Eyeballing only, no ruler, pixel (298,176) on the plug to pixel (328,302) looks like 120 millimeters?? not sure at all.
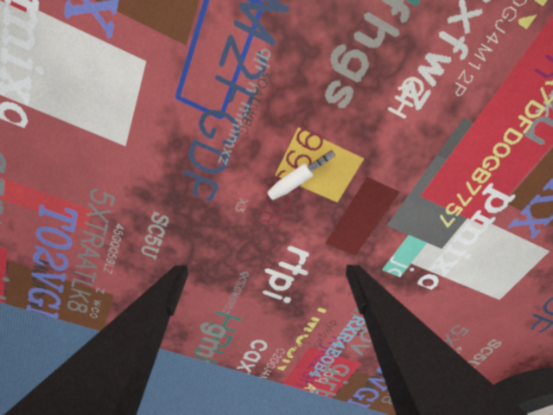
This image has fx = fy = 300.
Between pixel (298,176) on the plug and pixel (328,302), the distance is 87 millimeters.
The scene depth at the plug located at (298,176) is 140 millimeters.
